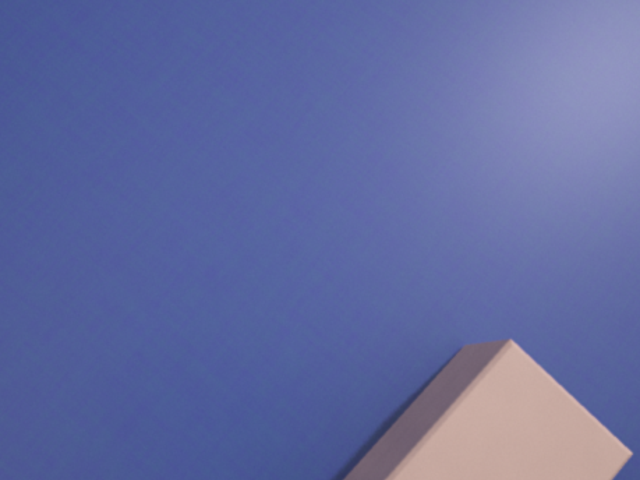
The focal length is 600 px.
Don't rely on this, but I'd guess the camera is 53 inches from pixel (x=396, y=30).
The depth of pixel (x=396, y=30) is 7 inches.
